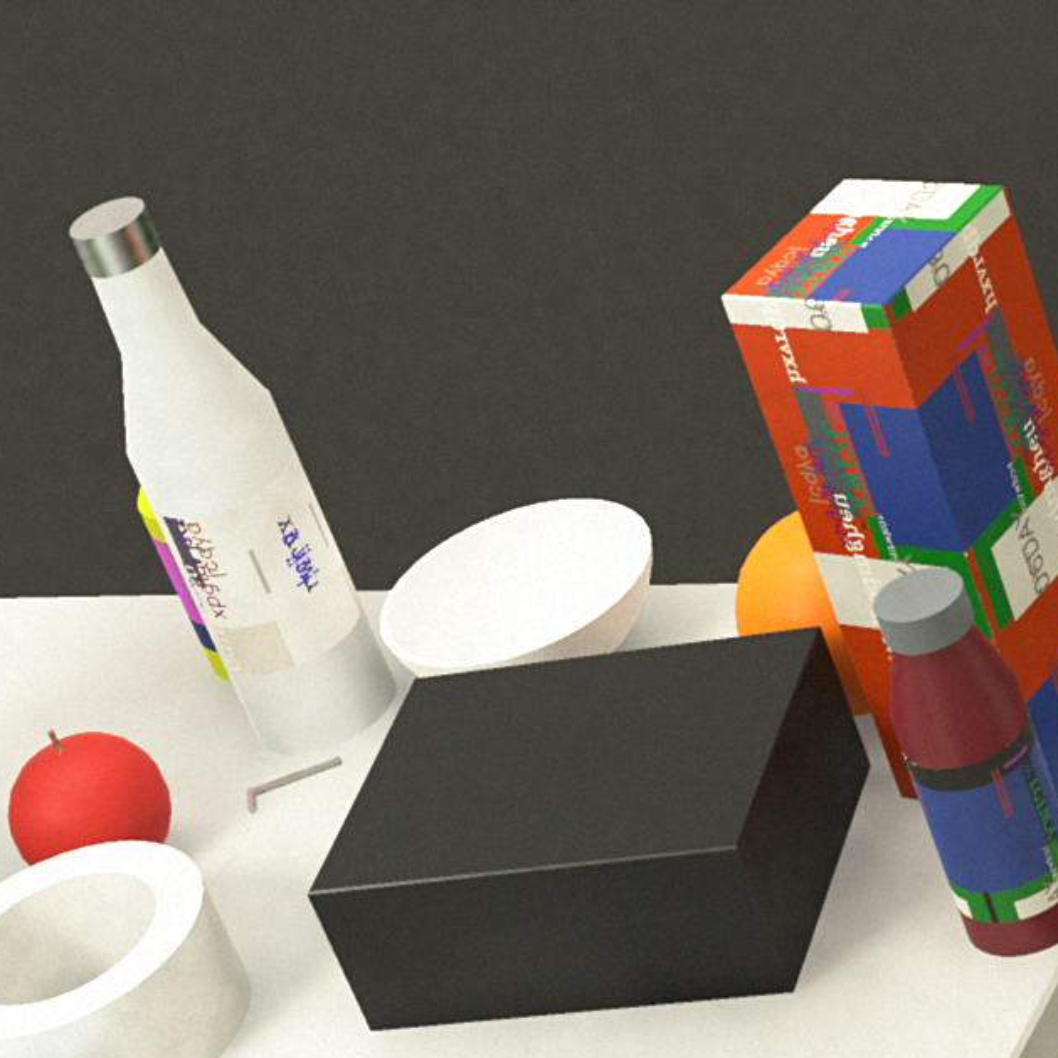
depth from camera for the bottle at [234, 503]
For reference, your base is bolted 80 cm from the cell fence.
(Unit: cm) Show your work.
Actual span ≈ 5.7 cm
Edges: (152, 504), (289, 444)
Span in the image = √((289 - 152)² + (504 - 444)²) = 150 px
Focal length ≈ 4000 px
Depth = focal length · actual span / span in the image = 4000 · 5.7 / 150 = 152.0 cm
